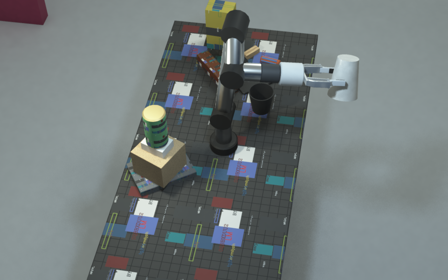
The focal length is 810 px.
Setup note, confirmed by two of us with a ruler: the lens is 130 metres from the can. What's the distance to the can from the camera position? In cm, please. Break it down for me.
130 metres can't be right, so I'll go by the picture.
True size ~ 13.1 cm
Edges: (152, 105), (158, 148)
Size in pixels = sqrt((158 - 152)**2 + (148 - 105)**2) = 43 px
Distance from the camera = focal length * true size / size in pixels = 810 * 13.1 / 43 = 246.8 cm
